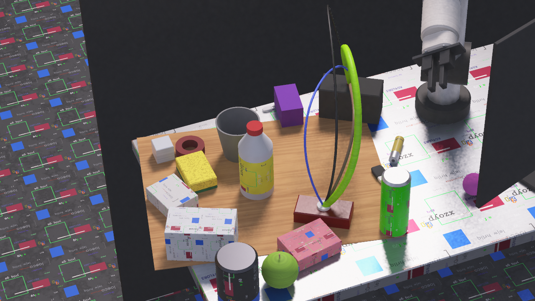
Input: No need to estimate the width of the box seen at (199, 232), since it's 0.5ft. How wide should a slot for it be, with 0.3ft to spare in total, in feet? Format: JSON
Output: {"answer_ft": 0.8}
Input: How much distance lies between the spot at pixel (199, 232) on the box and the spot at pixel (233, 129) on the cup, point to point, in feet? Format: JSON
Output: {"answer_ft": 1.2}
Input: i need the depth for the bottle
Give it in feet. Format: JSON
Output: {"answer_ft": 9.2}
